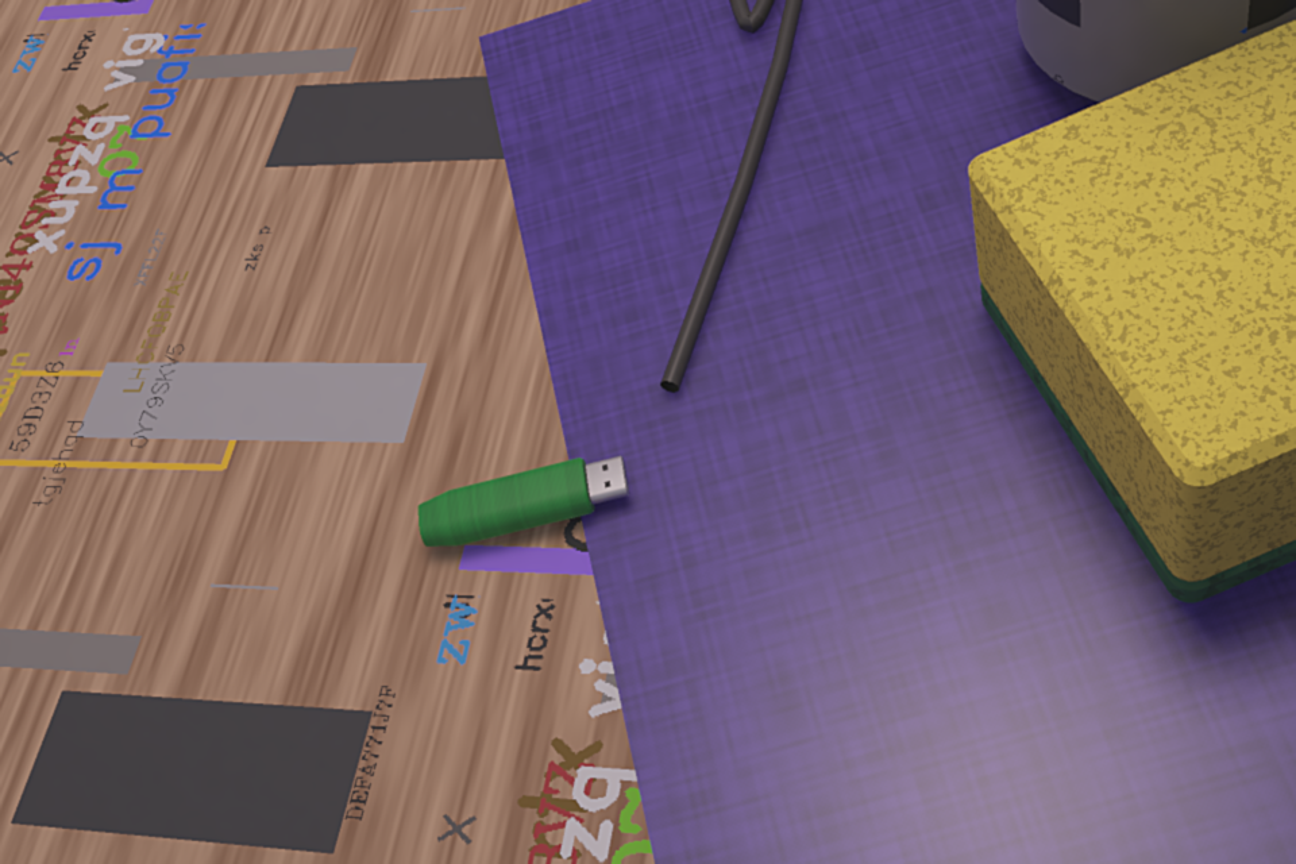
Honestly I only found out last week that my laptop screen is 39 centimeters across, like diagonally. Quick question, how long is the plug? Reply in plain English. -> 4 centimeters.
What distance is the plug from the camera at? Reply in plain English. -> Somewhere near 29 centimeters.
